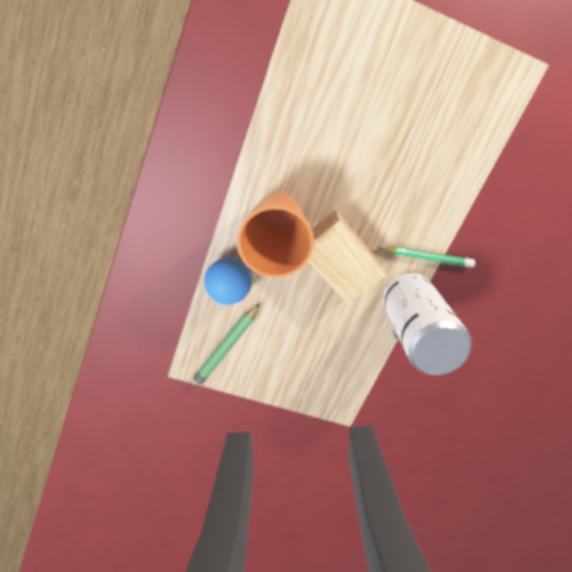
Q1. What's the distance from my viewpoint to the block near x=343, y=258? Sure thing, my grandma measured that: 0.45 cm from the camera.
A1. I think there's been a mix-up: it looks like 0.445 metres, not 0.45 cm.

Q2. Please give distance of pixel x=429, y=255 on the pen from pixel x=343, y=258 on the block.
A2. Roughly 0.117 metres.

